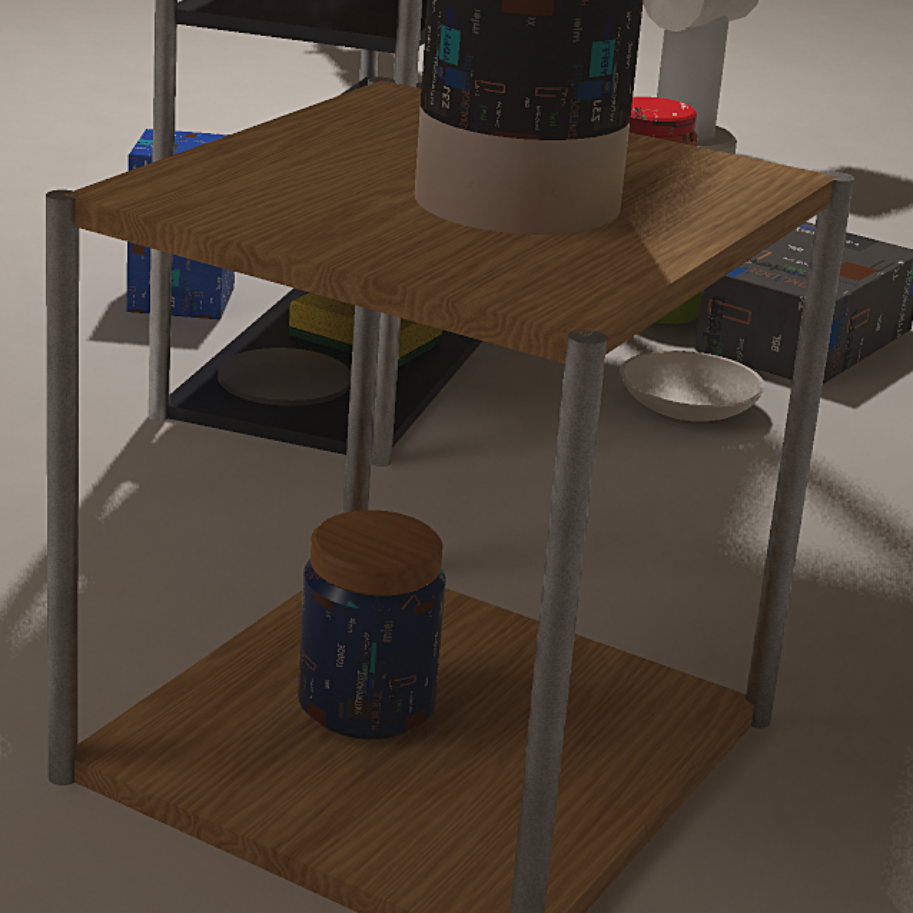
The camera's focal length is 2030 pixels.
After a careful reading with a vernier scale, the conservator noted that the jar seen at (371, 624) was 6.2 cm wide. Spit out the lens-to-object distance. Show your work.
Real size = 6.2 cm (your figure)
Edge pixels: (302, 620), (441, 628)
Apparent size = √((441 − 302)² + (628 − 620)²) = 139 px
Depth = focal length × real size / apparent size = 2030 × 6.2 / 139 = 90.5 cm
